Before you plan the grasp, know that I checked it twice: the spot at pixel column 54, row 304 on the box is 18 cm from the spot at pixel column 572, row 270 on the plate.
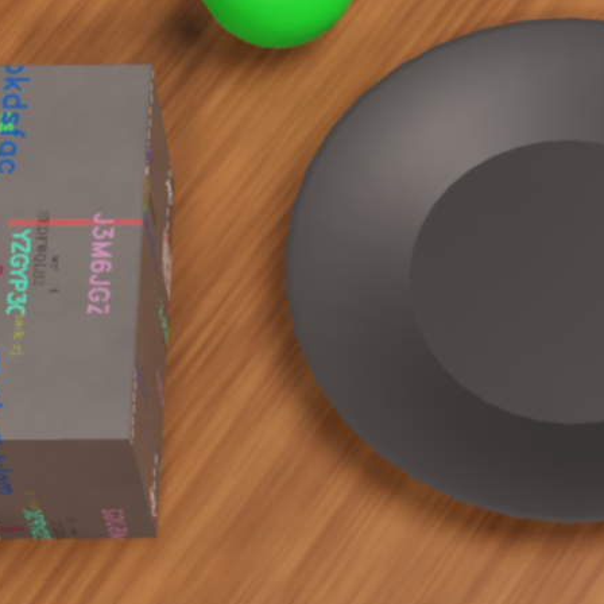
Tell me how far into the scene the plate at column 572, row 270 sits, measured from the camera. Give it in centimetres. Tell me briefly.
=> The camera is 87.1 cm from the plate at column 572, row 270.
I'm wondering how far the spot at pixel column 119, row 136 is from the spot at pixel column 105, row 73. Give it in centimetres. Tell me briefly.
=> I get 2.4 cm.
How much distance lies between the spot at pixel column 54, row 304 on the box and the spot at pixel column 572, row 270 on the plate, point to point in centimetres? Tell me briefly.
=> Straight line: 18 cm.
